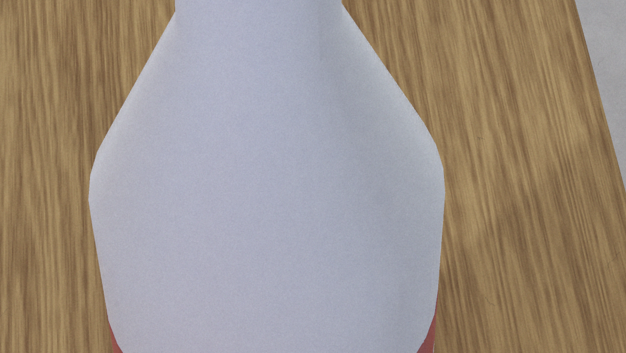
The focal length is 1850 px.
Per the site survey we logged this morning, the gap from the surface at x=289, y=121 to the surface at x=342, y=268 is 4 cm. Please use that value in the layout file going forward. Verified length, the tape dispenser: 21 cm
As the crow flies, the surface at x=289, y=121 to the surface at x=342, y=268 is 4 cm.
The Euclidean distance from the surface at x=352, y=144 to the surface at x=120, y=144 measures 6 cm.
